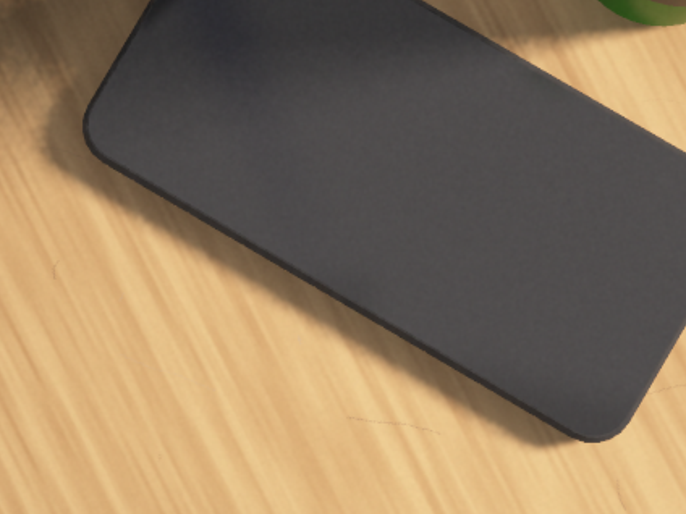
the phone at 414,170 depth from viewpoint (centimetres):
22
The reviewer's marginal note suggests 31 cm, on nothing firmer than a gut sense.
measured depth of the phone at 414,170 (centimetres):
22
